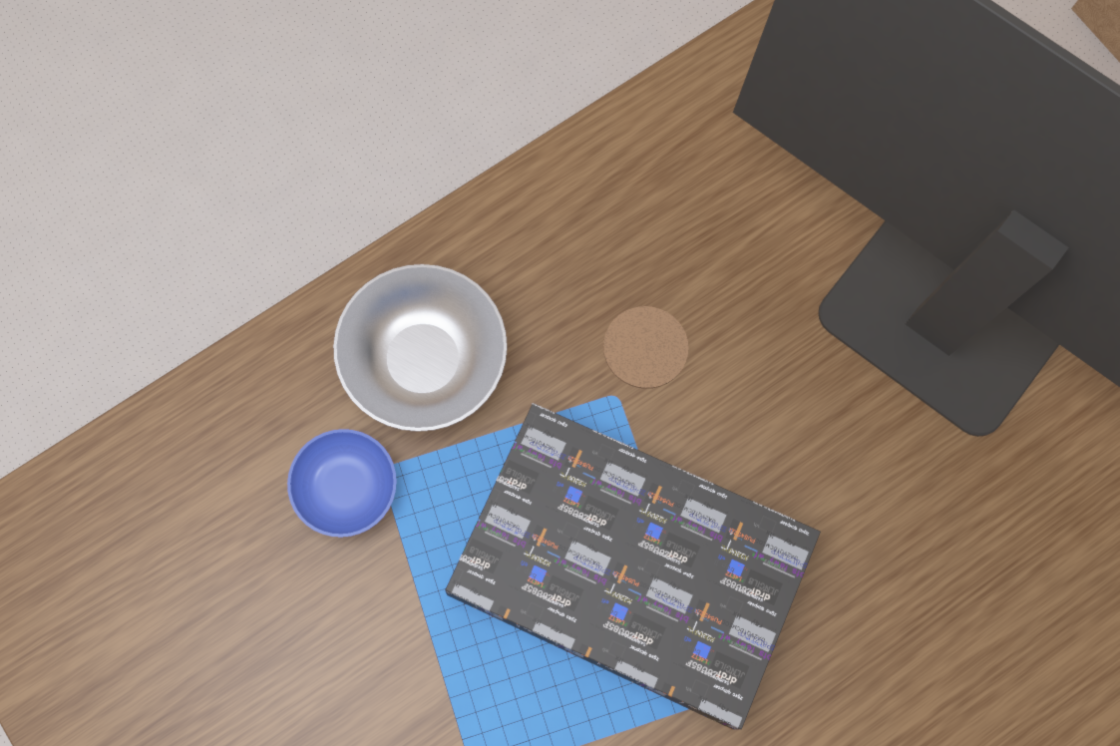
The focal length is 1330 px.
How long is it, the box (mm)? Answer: 307 millimeters
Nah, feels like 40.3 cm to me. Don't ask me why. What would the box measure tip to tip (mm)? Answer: 307 millimeters
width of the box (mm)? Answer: 206 millimeters
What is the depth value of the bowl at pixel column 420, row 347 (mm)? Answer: 1398 millimeters
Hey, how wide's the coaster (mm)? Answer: 88 millimeters
